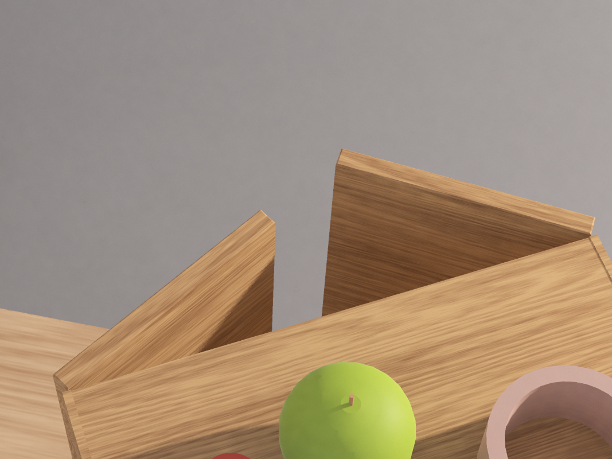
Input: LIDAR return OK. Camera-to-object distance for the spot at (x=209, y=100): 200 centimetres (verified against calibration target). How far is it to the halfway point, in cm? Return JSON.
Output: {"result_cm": 100}
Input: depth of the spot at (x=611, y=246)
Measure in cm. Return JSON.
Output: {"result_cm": 191}
